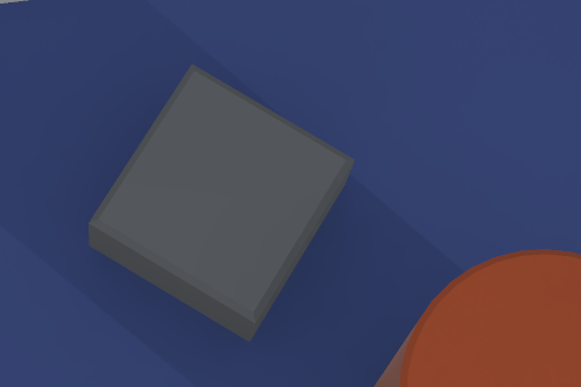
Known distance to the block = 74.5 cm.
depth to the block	74.5 cm
